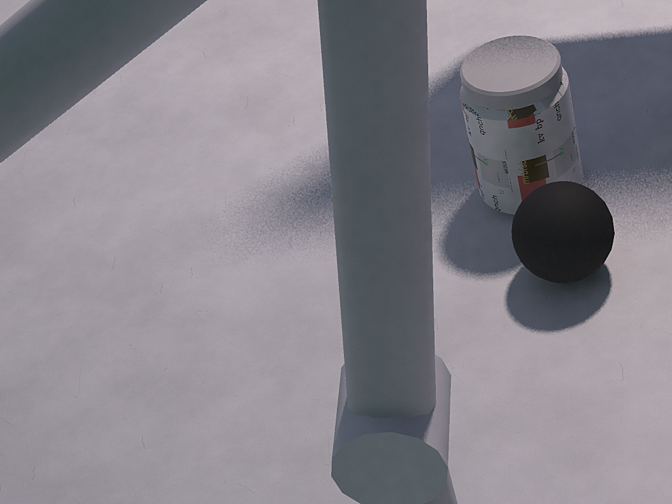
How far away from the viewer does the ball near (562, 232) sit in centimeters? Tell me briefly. Maybe 105.7 centimetres.
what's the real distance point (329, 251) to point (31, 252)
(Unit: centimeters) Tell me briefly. Estimated: 23.7 centimetres.
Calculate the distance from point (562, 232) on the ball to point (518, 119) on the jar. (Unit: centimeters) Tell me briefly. Roughly 8.9 centimetres in a straight line.
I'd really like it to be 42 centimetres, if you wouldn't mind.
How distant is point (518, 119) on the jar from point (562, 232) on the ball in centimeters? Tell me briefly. About 8.9 centimetres, straight-line.
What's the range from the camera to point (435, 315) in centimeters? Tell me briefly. Estimated at 110.5 centimetres.
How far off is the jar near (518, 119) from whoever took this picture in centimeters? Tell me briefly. Close to 109.9 centimetres.
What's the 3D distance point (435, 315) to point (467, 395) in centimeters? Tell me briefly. Around 7.9 centimetres.
